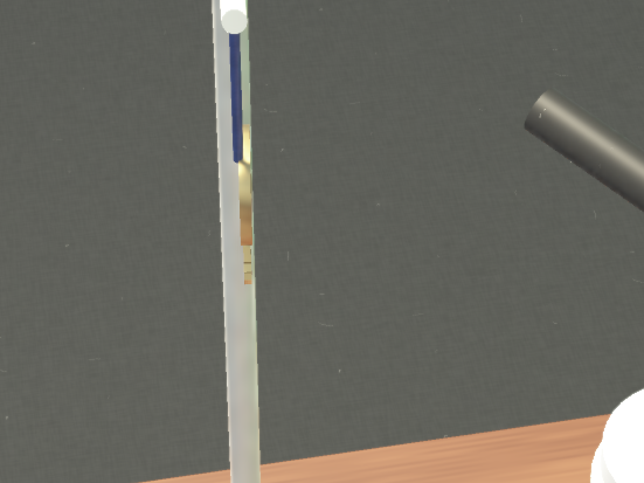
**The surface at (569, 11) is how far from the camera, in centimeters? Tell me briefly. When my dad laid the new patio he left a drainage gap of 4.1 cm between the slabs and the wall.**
Roughly 249.5 cm.

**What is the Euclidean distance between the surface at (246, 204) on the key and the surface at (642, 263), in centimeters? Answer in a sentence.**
They're about 161.3 cm apart.

